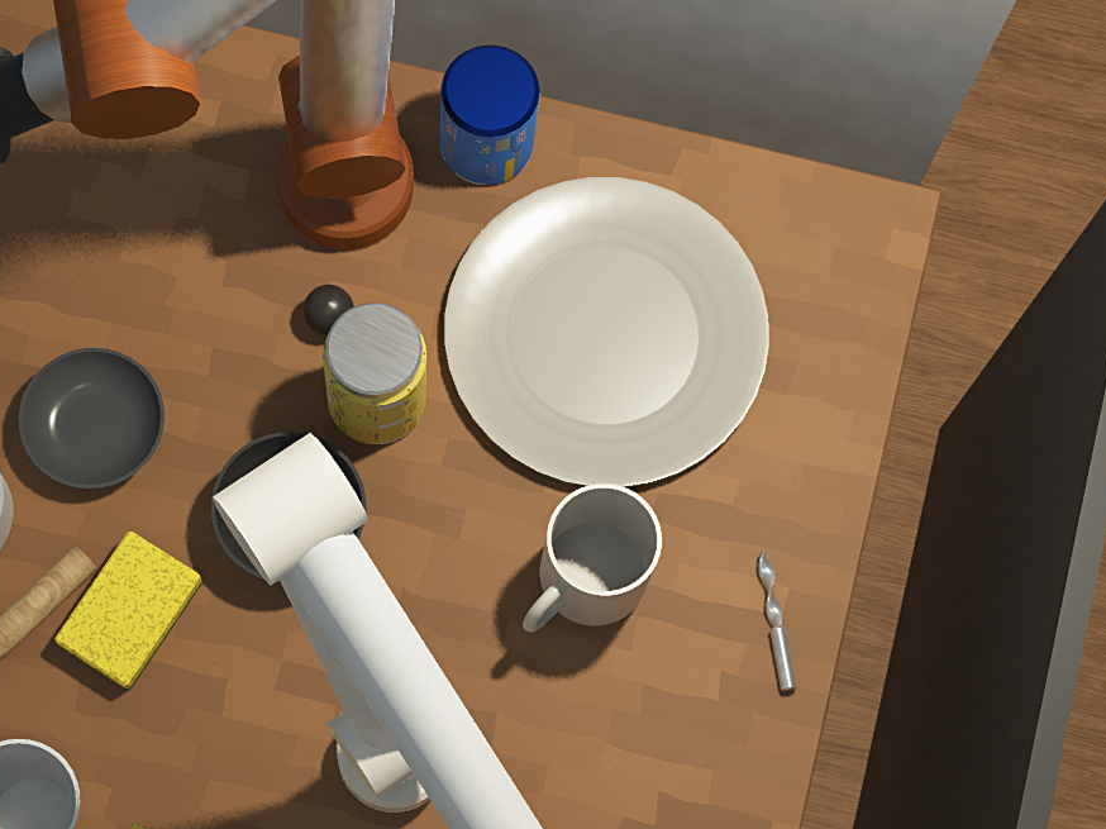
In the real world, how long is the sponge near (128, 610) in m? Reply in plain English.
0.1 m end to end.
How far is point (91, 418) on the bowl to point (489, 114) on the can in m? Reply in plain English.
Somewhere around 0.38 m.
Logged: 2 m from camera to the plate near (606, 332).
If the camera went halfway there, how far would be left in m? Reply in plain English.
It works out to 1 m.
